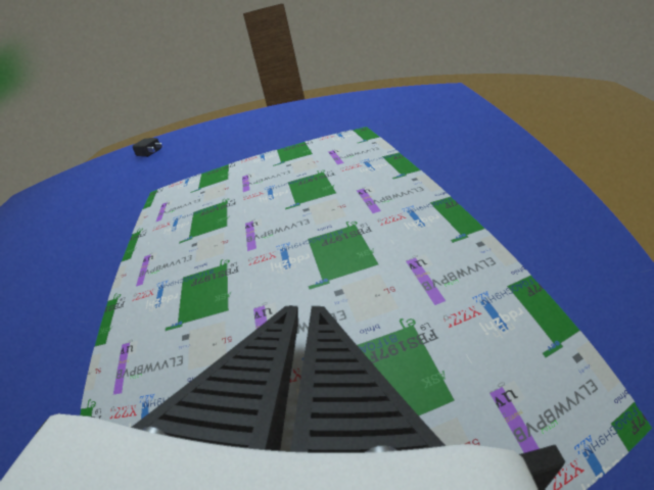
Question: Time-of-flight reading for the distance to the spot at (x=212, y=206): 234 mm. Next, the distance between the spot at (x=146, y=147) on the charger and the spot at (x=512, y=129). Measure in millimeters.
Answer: approx. 433 mm

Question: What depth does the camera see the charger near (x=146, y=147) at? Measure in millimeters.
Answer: approx. 383 mm

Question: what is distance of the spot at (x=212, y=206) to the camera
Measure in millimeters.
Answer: 234 mm

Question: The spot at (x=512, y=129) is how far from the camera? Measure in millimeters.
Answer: approx. 258 mm

